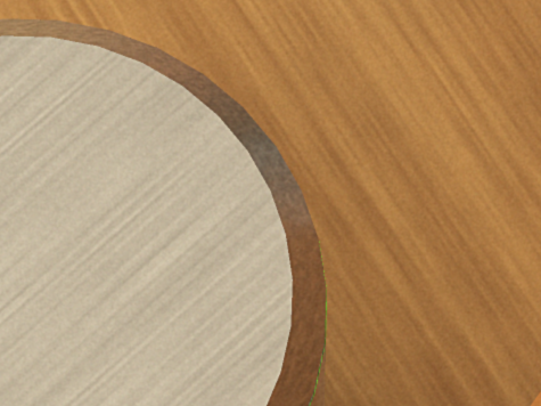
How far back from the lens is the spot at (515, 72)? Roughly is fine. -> ~0.57 m
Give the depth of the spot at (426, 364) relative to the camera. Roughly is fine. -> ~0.55 m
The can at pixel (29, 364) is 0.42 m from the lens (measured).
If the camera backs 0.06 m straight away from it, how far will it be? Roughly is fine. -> 0.48 m
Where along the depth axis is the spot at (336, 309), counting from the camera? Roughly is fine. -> ~0.53 m
